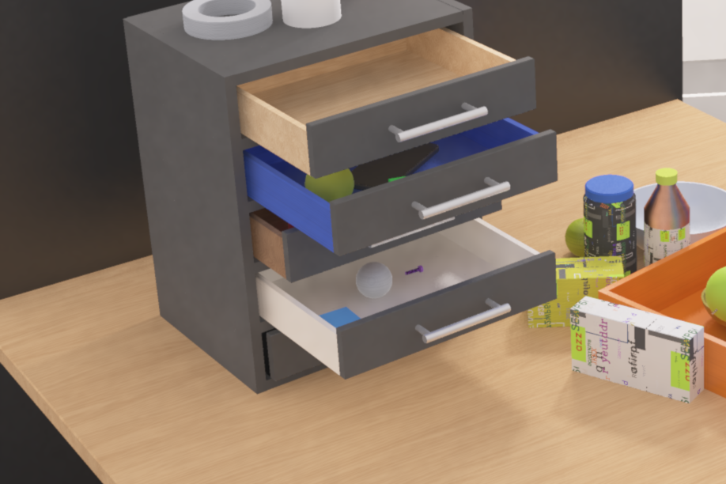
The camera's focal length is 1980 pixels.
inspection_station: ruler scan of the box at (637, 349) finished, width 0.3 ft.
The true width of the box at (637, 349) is 0.3 ft.
